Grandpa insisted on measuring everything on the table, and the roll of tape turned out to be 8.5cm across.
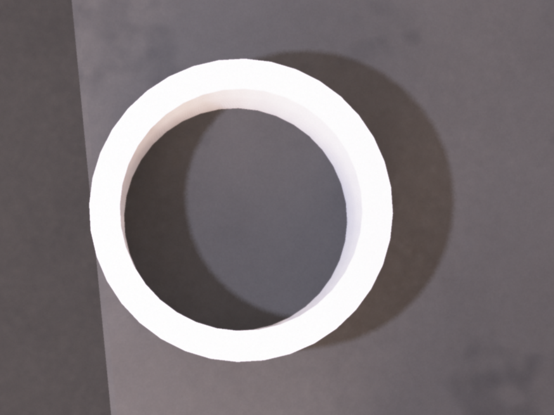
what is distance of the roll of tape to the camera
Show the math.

Actual size ≈ 8.5 cm (from the question)
Endpoints: (105, 142), (376, 277)
Apparent size = √((376 - 105)² + (277 - 142)²) = 303 px
Focal length ≈ 1690 px
Depth = focal length · actual size / apparent size = 1690 · 8.5 / 303 = 47.4 cm
